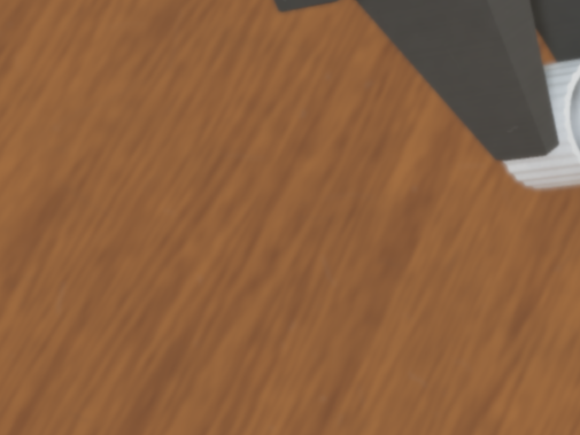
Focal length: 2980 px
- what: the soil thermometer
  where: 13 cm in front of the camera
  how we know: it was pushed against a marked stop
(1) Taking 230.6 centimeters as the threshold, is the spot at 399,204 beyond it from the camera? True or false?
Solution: false
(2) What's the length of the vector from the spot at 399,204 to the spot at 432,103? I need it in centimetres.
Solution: 9.3
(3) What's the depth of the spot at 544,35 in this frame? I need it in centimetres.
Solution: 67.3
